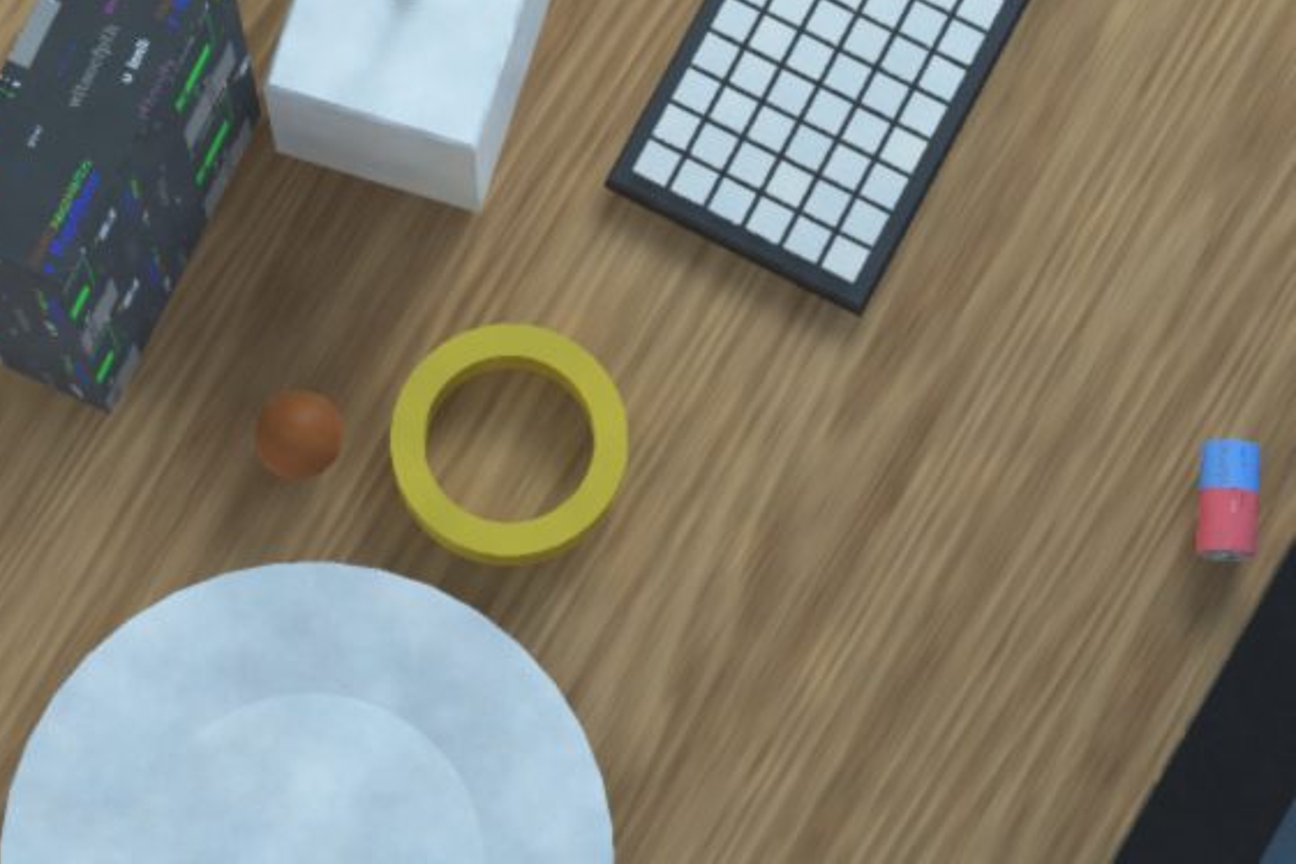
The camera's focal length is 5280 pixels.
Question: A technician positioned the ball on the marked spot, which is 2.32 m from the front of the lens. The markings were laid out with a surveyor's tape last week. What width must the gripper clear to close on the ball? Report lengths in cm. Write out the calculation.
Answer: Depth = 232.0 cm (from the question)
Endpoints: (255, 435), (343, 435)
Span in pixels = 343 - 255 = 88 px
Real span = depth · span in pixels / focal length = 232.0 · 88 / 5280 = 3.9 cm
